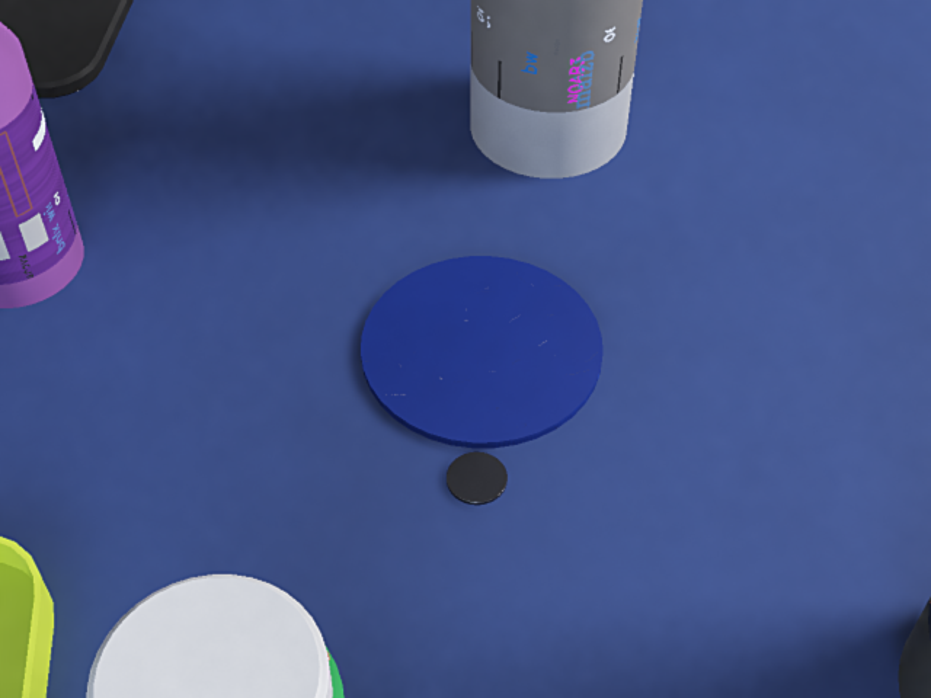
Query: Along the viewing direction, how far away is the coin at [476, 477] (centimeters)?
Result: 52.4 centimetres
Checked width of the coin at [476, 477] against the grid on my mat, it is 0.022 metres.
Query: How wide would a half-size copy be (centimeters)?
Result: 1.1 centimetres
